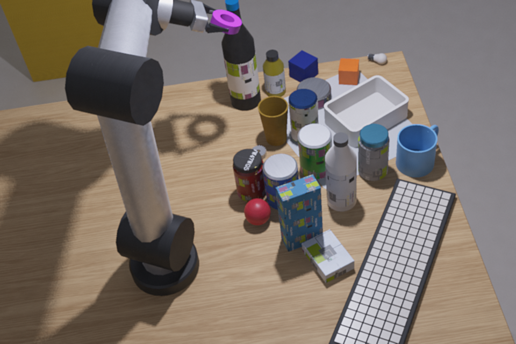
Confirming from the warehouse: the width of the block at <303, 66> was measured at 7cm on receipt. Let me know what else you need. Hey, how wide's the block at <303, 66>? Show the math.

Real size: about 7.0 cm (from the question)
There's nothing to calculate: the width is 7.0 cm.
